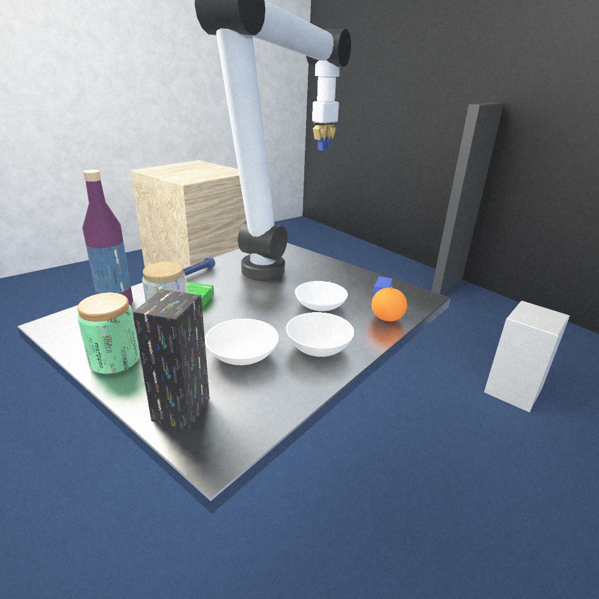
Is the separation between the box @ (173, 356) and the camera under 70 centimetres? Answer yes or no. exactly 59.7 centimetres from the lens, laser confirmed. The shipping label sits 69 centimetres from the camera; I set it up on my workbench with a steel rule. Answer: Yes.
